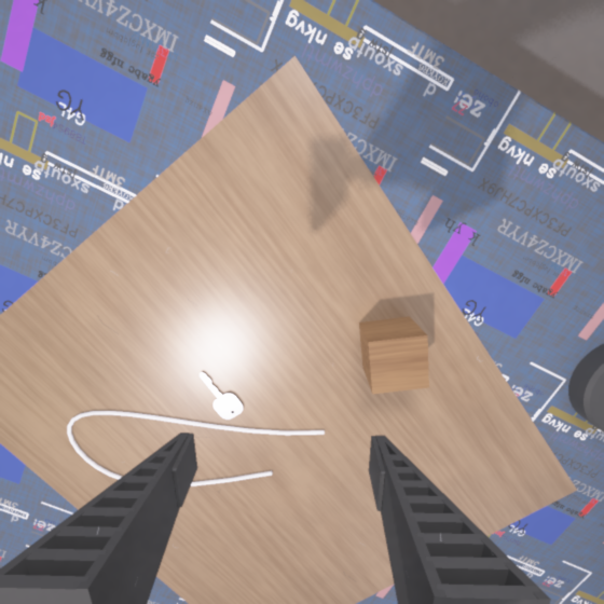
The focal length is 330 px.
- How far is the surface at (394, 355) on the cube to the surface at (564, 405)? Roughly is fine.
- Between the surface at (394, 355) on the cube and the surface at (564, 405), the distance is 20 centimetres.
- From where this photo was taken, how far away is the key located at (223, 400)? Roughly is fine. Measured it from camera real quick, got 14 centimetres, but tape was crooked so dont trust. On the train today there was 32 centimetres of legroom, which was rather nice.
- The z-distance from the camera to the key located at (223, 400) is 31 centimetres.
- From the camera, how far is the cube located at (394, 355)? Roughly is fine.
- The camera sees the cube located at (394, 355) at a depth of 26 centimetres.
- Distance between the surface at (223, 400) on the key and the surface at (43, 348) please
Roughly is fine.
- Straight-line distance, the surface at (223, 400) on the key to the surface at (43, 348): 17 centimetres.
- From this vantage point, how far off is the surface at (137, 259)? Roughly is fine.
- Measured from the camera, the surface at (137, 259) is 28 centimetres away.
